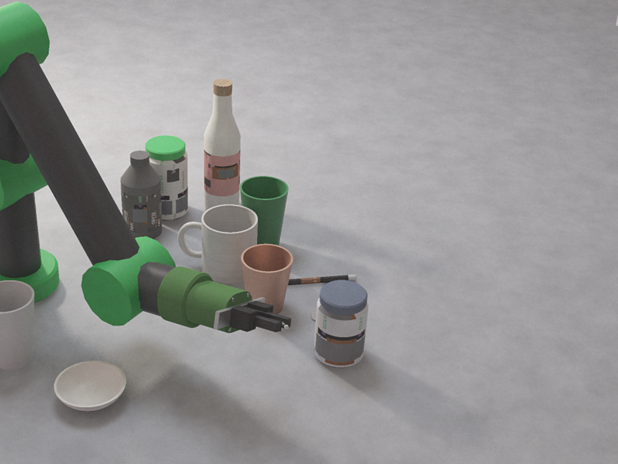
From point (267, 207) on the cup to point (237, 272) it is 0.11 meters.
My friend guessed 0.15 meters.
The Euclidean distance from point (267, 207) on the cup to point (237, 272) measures 0.11 meters.
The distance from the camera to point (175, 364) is 1.36 meters.
